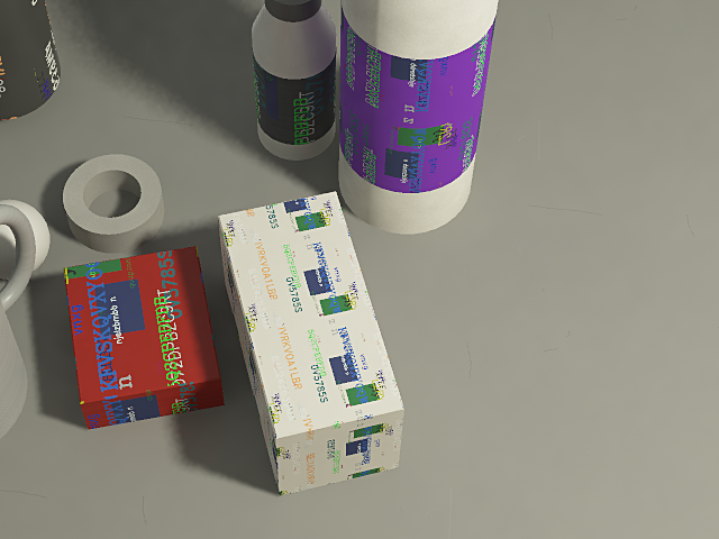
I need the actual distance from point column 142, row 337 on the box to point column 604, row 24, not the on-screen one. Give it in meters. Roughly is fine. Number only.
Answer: 0.36
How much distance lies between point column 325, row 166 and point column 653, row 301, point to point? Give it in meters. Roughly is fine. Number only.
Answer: 0.2
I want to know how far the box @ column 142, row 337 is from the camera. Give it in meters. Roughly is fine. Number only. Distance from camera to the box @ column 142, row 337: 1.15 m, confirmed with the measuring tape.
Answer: 1.15
